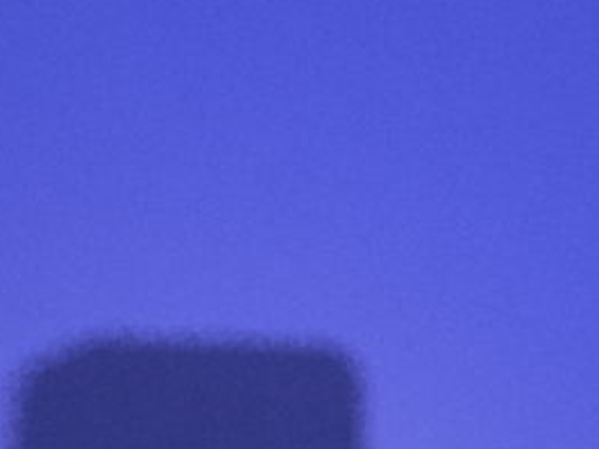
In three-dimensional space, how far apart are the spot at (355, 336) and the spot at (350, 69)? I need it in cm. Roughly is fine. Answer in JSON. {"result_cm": 5}
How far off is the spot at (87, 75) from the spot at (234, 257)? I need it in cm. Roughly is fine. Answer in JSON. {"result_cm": 4}
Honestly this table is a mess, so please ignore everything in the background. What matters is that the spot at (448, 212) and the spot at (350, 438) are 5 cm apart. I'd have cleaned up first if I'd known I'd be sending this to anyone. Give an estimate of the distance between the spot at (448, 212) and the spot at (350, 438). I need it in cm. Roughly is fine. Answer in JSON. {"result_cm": 5}
